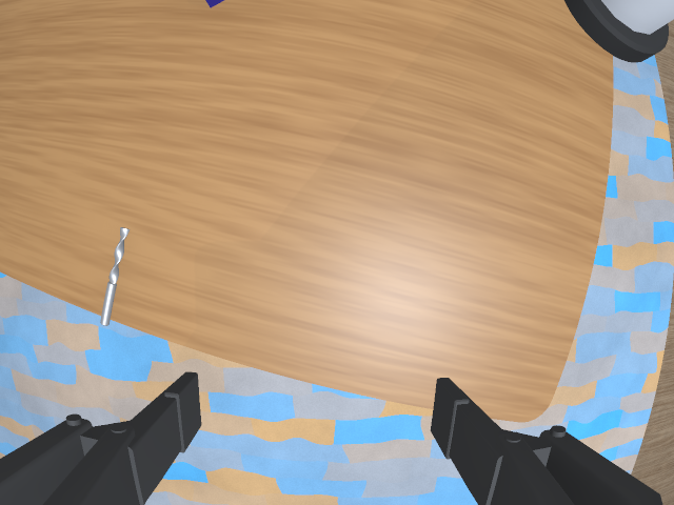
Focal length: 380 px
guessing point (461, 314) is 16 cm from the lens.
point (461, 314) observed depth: 19 cm
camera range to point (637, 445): 19.4 cm
